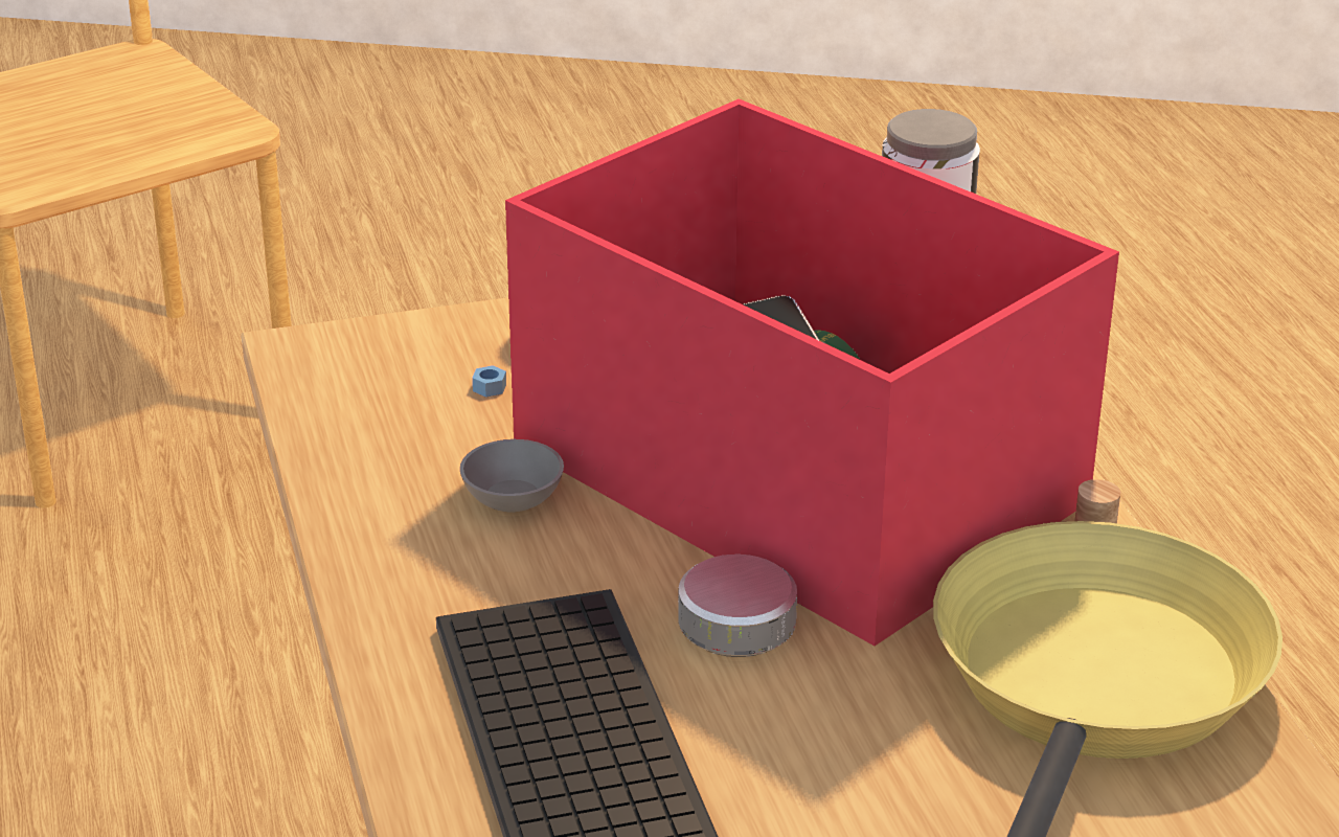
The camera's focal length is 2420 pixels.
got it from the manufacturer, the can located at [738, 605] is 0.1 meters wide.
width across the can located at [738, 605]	0.1 meters
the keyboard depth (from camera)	1.95 meters
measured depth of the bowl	2.27 meters
